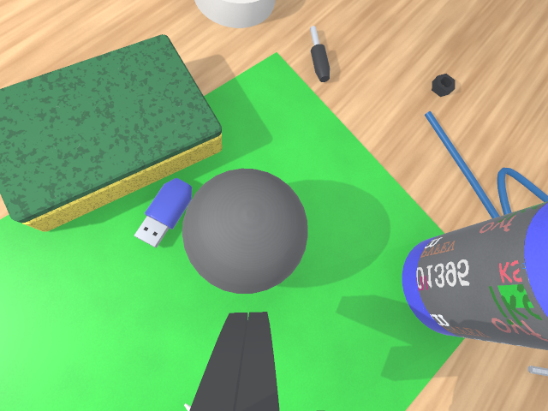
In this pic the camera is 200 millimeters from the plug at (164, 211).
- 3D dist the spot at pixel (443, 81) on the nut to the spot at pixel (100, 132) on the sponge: 265 millimeters
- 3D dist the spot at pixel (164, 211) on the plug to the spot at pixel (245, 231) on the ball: 76 millimeters
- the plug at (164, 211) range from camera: 200 millimeters
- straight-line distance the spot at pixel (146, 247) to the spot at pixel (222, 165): 73 millimeters
